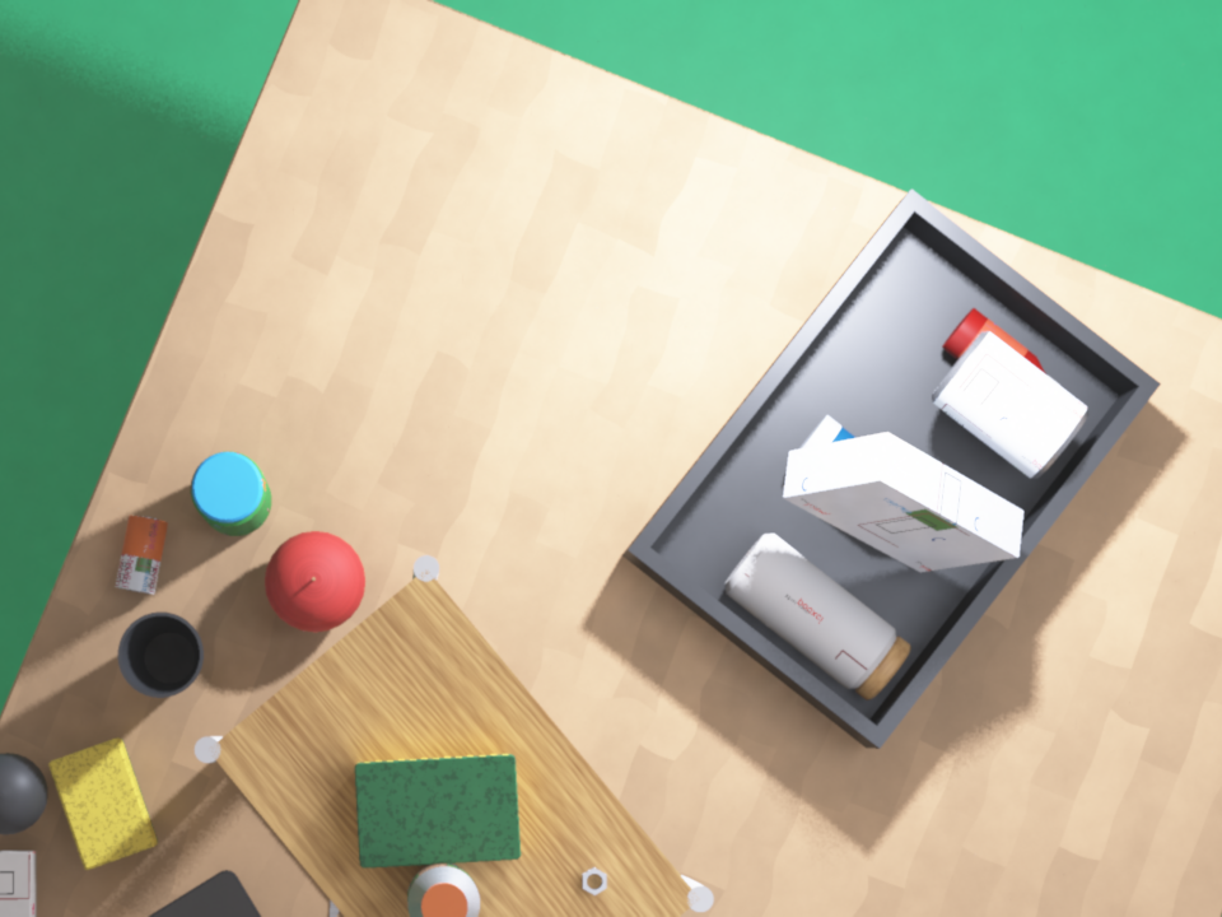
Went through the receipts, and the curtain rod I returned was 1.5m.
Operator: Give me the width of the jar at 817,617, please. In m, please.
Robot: 0.06m
